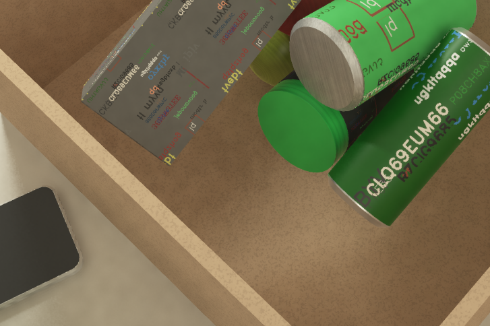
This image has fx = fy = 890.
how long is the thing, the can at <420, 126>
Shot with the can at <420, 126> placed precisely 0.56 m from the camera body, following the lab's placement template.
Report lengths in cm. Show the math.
Distance from the camera = 56.0 cm (given)
Edges: (352, 207), (489, 46)
Size in pixels = sqrt((489 - 352)**2 + (207 - 46)**2) = 211 px
Real size = distance from the camera * size in pixels / focal length = 56.0 * 211 / 890 = 13.3 cm
